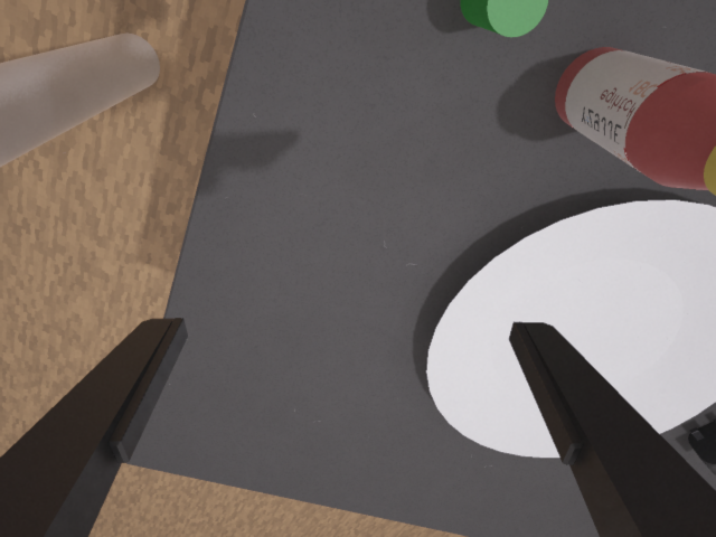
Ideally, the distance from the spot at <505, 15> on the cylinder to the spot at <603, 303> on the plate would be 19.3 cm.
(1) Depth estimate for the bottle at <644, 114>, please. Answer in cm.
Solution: 17.9 cm
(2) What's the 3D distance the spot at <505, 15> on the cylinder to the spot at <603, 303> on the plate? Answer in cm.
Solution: 23.6 cm
